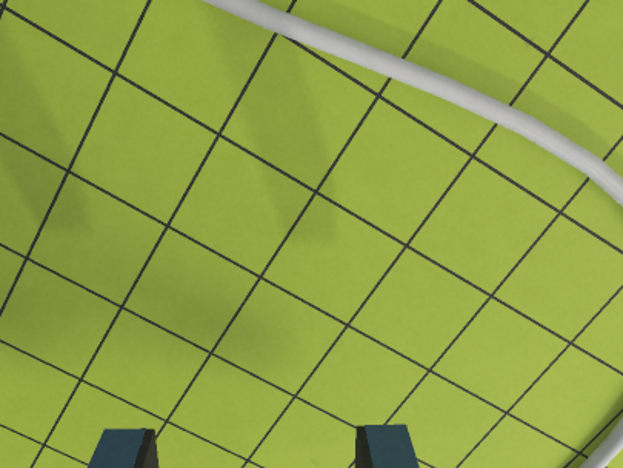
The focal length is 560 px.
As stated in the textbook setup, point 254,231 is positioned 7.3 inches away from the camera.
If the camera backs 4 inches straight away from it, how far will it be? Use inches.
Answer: 11.3
